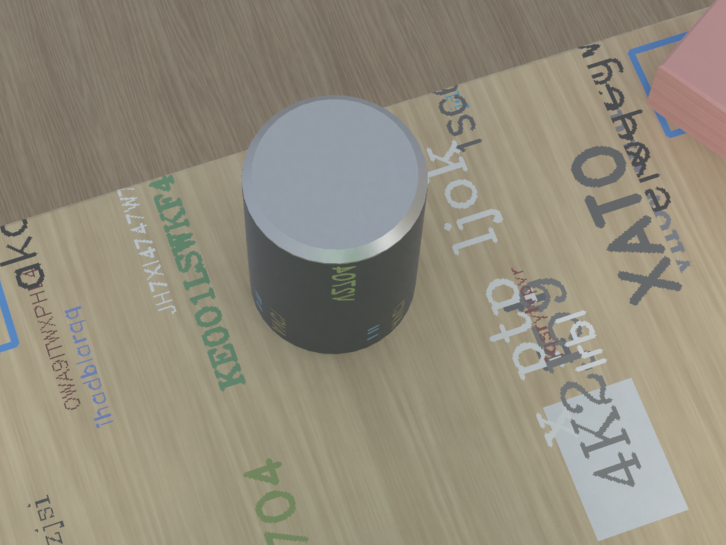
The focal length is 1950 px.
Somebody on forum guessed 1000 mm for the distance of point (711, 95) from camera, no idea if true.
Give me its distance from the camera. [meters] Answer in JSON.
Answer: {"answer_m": 0.869}
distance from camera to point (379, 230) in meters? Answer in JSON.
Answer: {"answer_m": 0.762}
